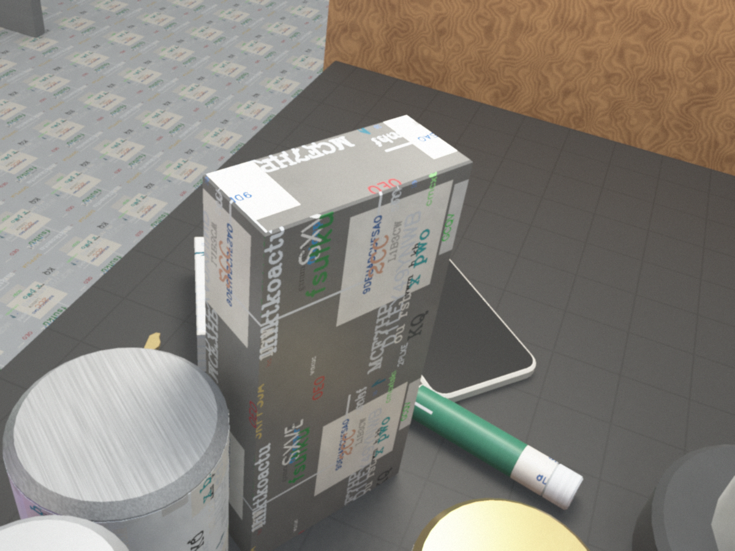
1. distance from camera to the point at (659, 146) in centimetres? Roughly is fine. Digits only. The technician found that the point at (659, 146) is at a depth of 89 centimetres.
89
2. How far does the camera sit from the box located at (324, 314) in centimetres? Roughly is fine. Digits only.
36
